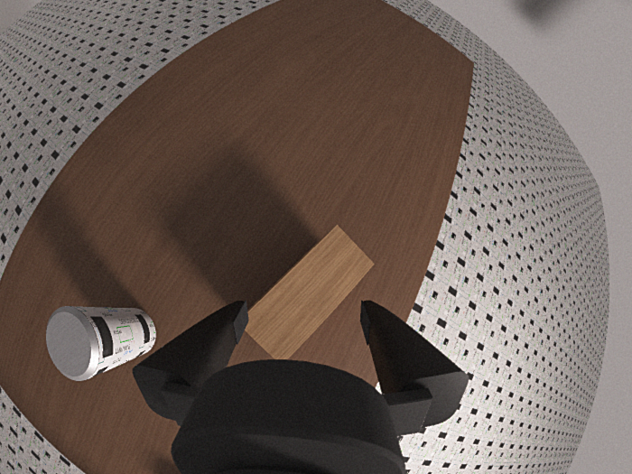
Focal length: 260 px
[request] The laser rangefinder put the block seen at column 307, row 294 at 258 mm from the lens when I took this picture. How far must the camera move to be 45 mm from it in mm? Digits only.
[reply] 213
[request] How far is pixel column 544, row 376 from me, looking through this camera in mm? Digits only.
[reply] 1462
